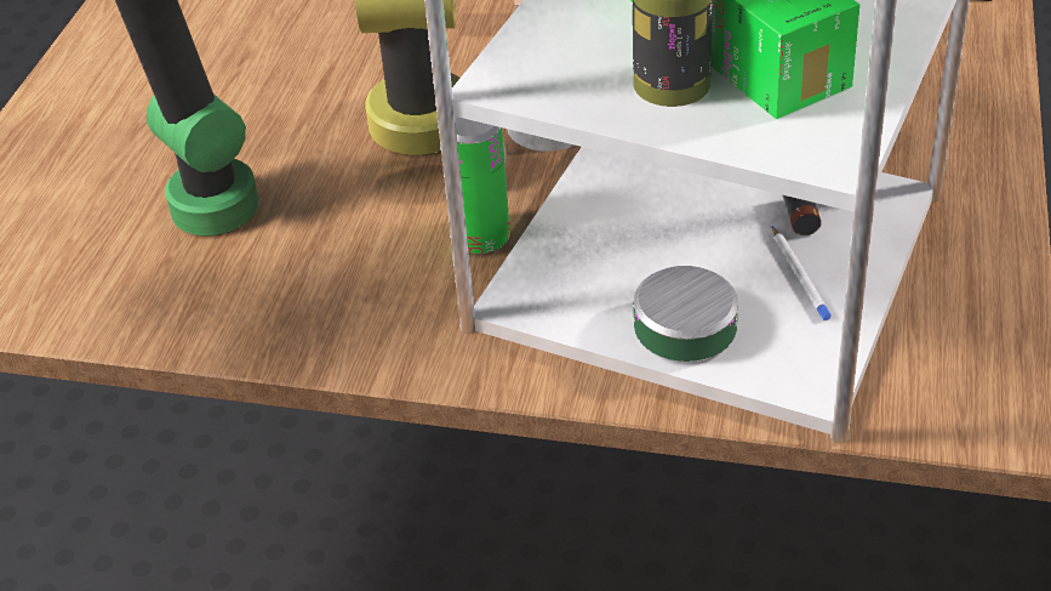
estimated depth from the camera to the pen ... 1.34 meters.
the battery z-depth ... 1.37 meters.
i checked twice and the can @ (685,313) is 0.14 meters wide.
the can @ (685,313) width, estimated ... 0.14 meters.
